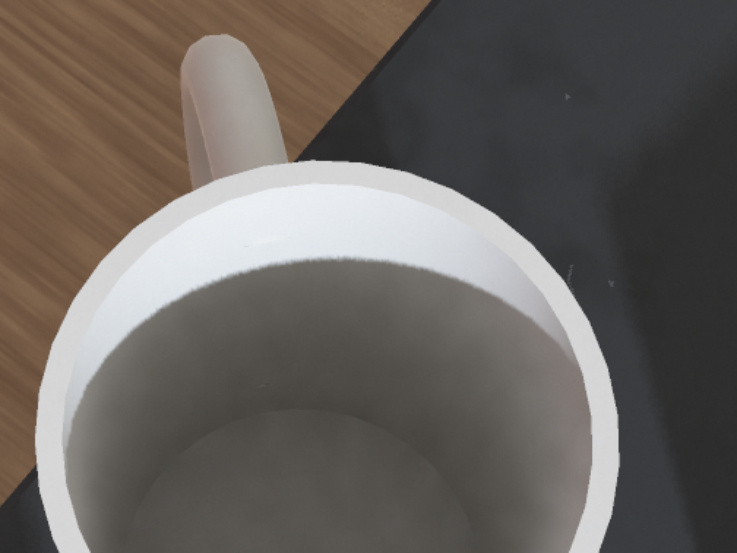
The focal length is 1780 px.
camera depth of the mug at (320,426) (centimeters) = 30
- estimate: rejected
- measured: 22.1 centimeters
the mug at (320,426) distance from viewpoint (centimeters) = 22.1
